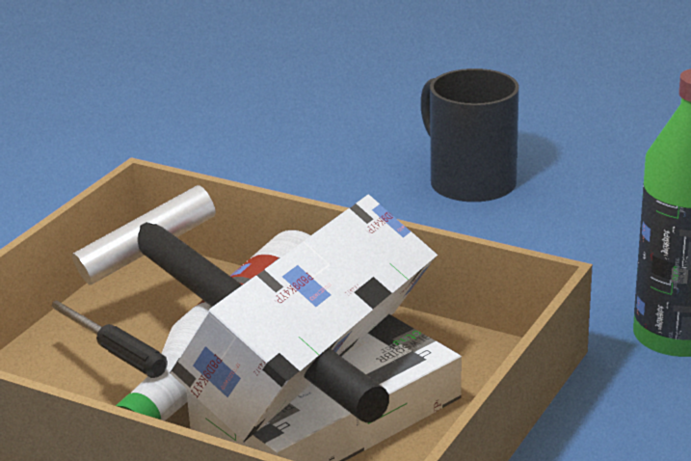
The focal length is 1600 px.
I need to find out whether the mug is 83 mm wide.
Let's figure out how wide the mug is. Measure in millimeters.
76 mm

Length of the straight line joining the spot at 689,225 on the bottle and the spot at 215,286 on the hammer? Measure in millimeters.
333 mm

